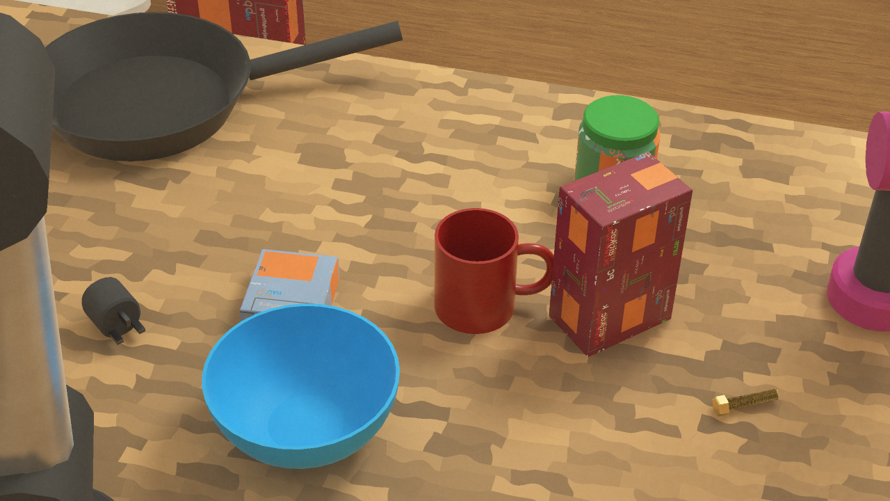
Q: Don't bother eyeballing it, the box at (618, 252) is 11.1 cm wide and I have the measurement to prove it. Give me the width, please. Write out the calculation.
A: Actual size = 11.1 cm (your figure)
There's nothing to calculate: the width is 11.1 cm.
